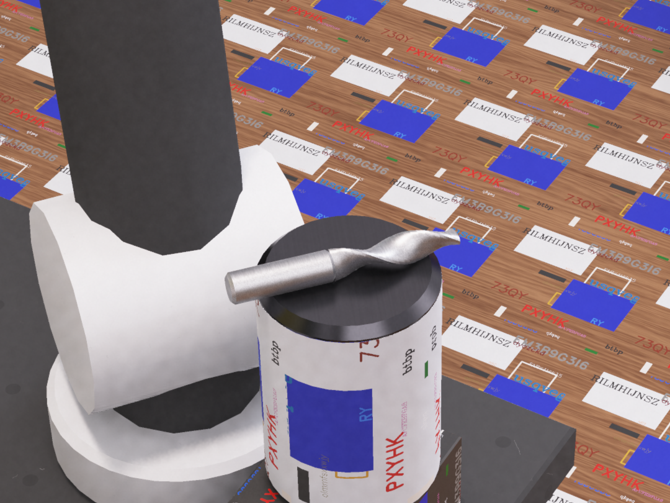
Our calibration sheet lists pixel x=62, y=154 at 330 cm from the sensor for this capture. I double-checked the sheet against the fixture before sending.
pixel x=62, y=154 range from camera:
330 cm
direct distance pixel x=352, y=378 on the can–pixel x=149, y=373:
18.1 cm
